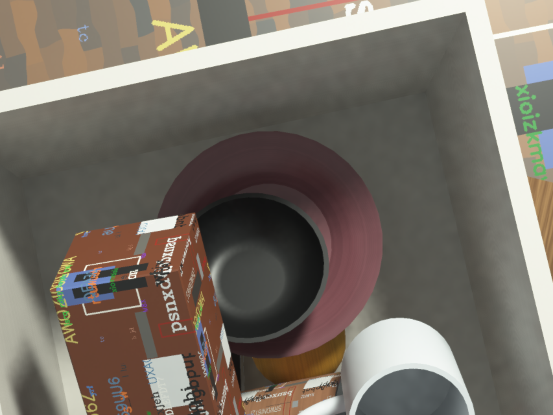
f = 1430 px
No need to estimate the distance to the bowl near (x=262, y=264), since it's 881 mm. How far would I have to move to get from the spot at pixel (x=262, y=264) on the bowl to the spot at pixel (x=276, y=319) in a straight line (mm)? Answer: 39
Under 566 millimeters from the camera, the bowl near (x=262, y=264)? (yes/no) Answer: no
